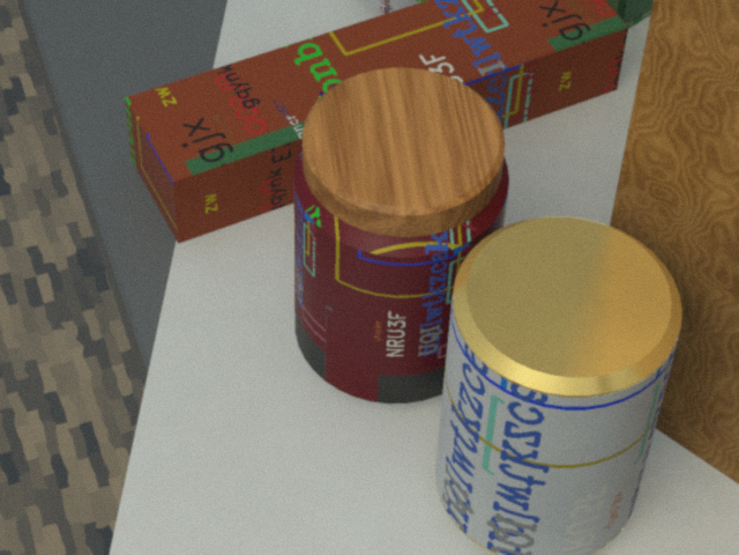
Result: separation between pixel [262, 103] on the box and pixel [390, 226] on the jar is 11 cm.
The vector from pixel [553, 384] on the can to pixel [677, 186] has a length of 6.2 cm.
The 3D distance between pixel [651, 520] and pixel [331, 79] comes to 16.9 cm.
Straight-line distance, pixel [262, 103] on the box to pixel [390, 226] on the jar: 11 cm.
